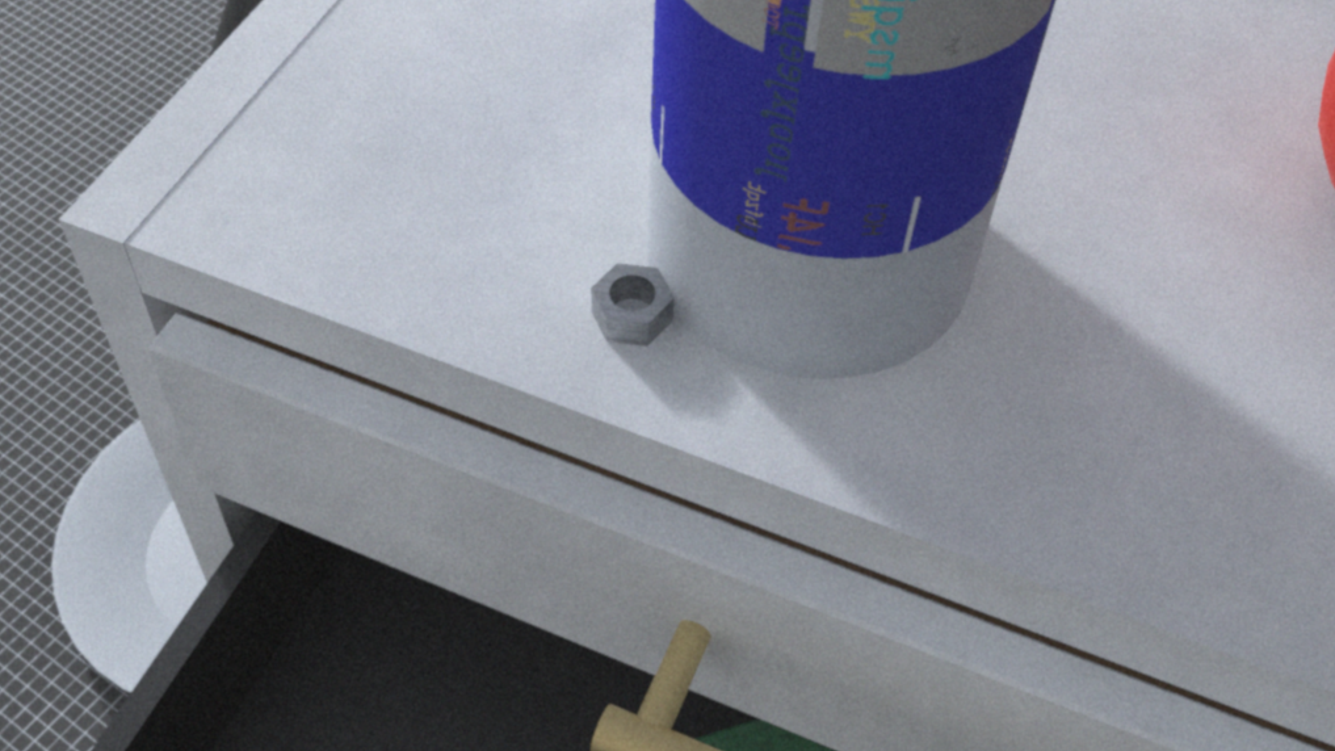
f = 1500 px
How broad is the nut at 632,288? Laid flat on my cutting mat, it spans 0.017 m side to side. 0.017 m
